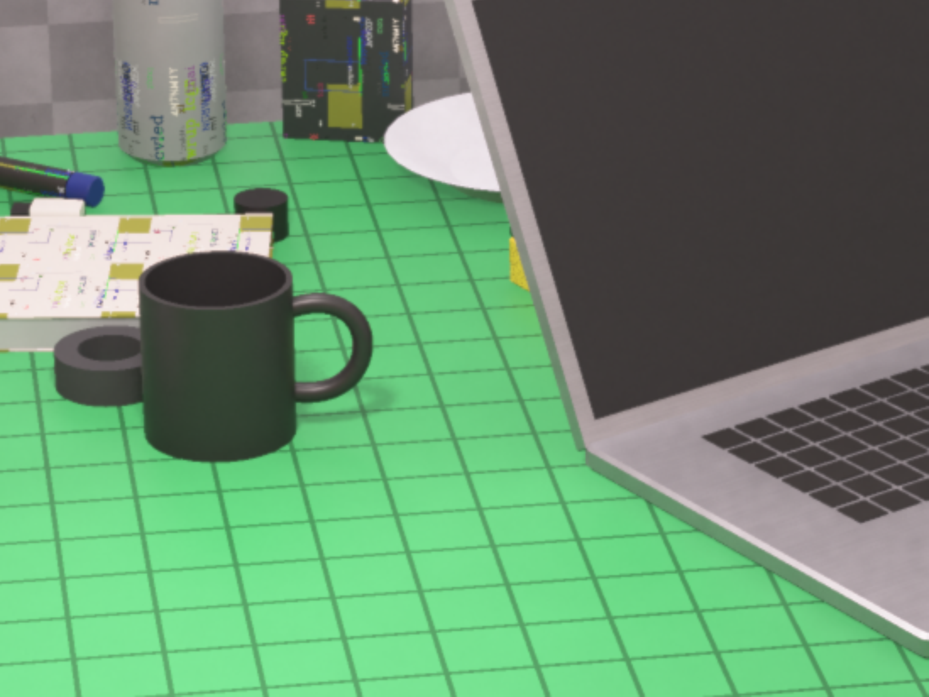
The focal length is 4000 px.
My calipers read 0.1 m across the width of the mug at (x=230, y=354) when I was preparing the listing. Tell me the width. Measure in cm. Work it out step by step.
Real span: about 10.0 cm (as stated)
Answer: 10.0 cm
